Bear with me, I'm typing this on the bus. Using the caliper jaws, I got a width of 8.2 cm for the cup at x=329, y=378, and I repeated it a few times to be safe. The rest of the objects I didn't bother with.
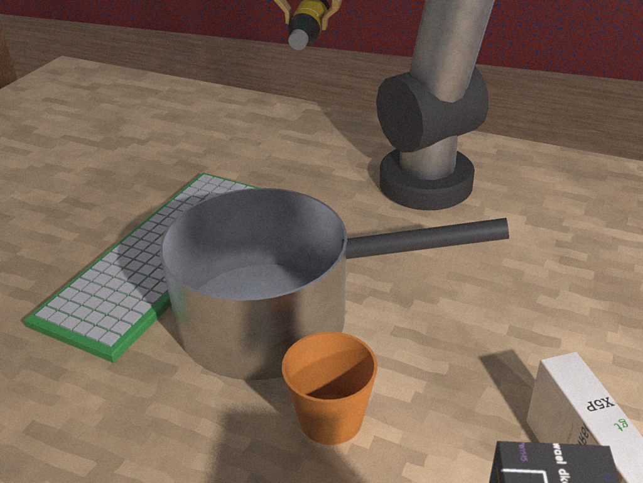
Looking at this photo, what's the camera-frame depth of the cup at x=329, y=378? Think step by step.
True size = 8.2 cm (your figure)
Edges: (292, 400), (376, 372)
Apparent size = √((376 − 292)² + (400 − 372)²) = 89 px
Focal length ≈ 720 px
Depth = focal length × true size / apparent size = 720 × 8.2 / 89 = 66.3 cm
